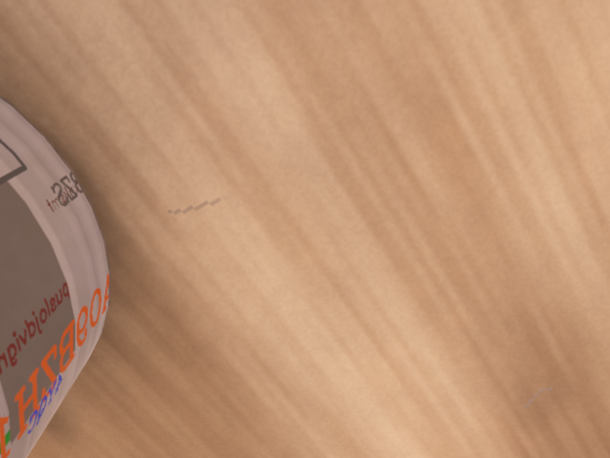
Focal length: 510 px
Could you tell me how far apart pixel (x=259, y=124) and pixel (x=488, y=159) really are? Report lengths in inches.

1.6 in or so.

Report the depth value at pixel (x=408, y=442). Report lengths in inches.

The camera is 4.4 in from pixel (x=408, y=442).

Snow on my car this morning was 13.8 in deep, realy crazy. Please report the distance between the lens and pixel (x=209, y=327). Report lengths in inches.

Roughly 4 in.

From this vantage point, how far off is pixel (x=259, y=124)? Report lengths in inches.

Approximately 3.3 in.

